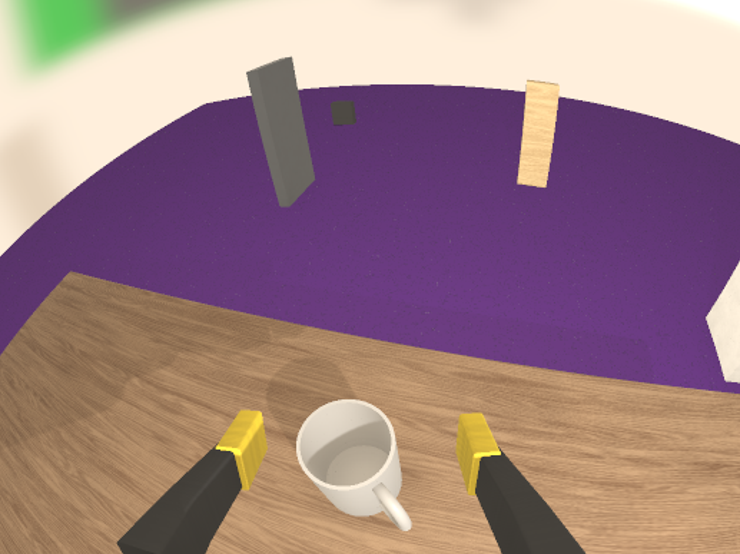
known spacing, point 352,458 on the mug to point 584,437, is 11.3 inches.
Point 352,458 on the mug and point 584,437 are 11.3 inches apart.
